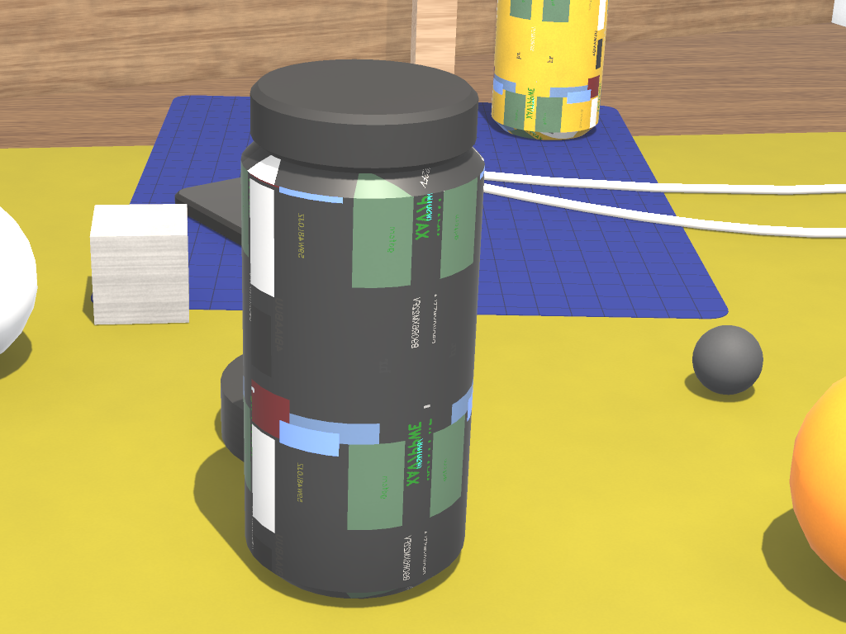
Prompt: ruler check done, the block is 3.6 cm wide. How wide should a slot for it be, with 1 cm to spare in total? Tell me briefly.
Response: That would be 4.6 cm.

